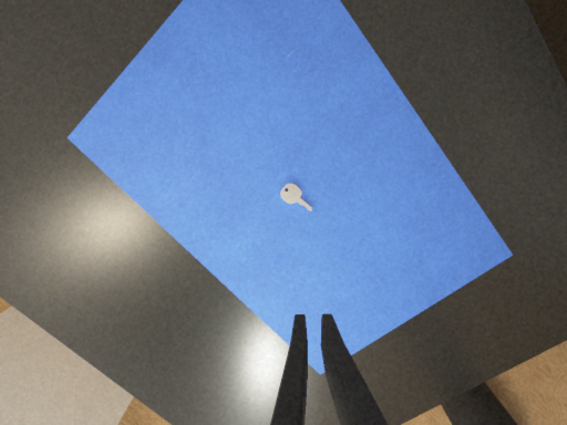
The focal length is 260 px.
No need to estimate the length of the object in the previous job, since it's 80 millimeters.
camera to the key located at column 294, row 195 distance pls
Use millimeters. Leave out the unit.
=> 300
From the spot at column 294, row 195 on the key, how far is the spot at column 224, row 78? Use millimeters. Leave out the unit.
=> 143
